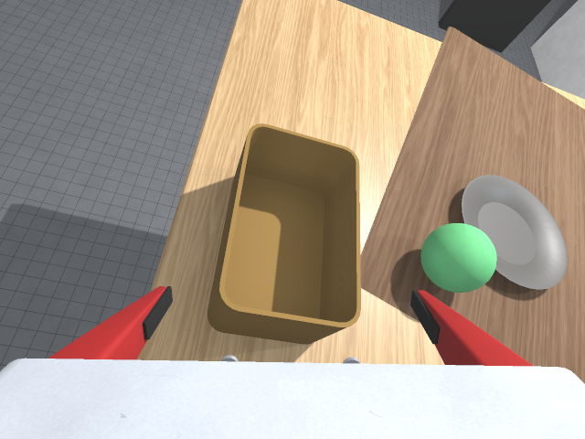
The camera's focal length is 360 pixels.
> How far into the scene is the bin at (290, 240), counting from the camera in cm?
33.9 centimeters
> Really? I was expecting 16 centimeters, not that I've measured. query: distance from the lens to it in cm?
33.9 centimeters
